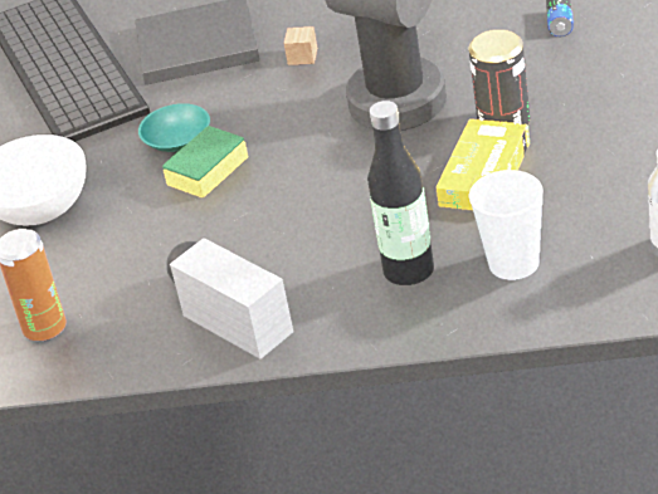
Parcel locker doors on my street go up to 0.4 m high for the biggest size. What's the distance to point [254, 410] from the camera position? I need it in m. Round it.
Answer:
About 3.3 m.
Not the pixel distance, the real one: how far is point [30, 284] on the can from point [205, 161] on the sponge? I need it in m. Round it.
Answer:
About 0.3 m.
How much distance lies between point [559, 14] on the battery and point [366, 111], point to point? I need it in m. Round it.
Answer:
About 0.3 m.
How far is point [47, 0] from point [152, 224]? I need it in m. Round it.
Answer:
About 0.6 m.
